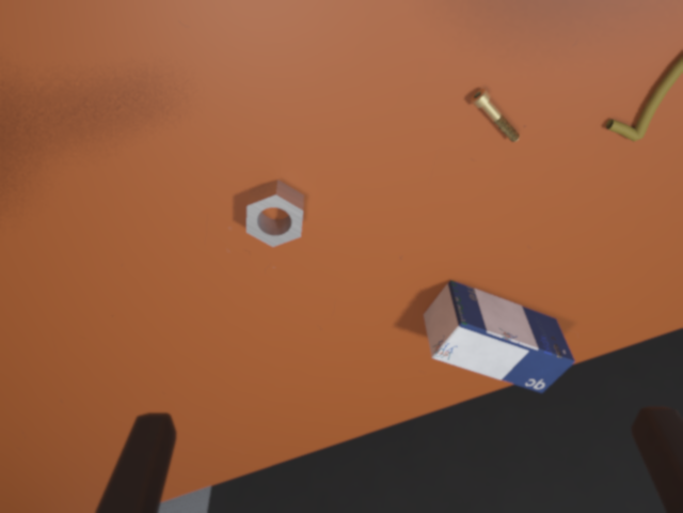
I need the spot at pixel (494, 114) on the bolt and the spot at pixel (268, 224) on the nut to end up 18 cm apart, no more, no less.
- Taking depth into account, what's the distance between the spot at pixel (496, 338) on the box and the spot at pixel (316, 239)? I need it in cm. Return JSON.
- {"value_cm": 13}
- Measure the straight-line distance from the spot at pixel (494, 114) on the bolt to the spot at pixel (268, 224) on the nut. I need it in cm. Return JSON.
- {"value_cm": 14.4}
